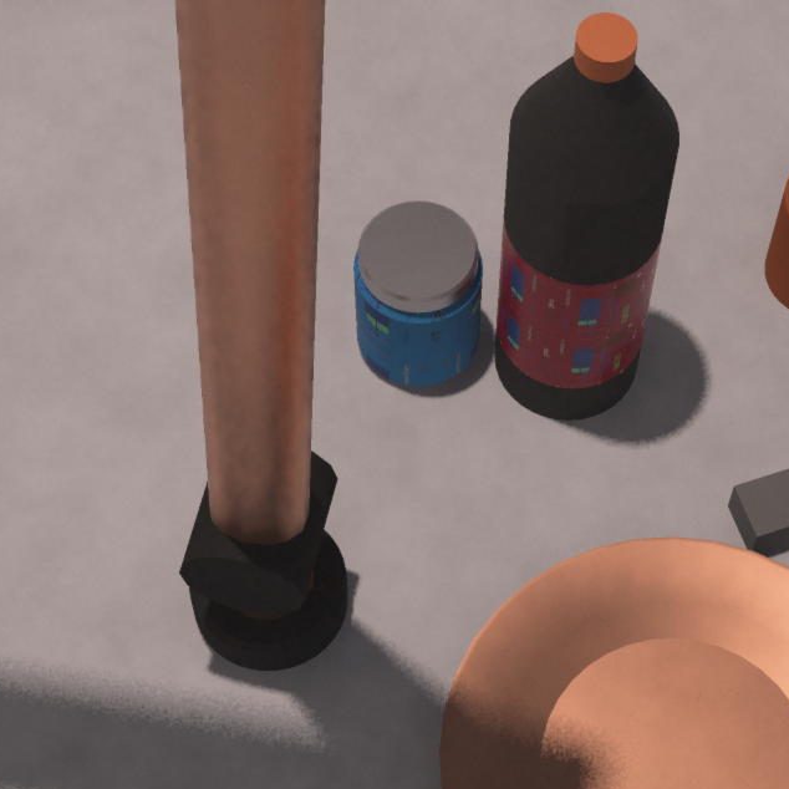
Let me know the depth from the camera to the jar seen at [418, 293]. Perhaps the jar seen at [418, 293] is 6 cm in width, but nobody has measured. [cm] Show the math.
Physical size ≈ 7.2 cm
Opposite edges: (355, 293), (480, 293)
Size in pixels = 480 − 355 = 125 px
Focal length ≈ 2130 px
Depth = focal length × physical size ÷ size in pixels = 2130 × 7.2 ÷ 125 = 122.7 cm
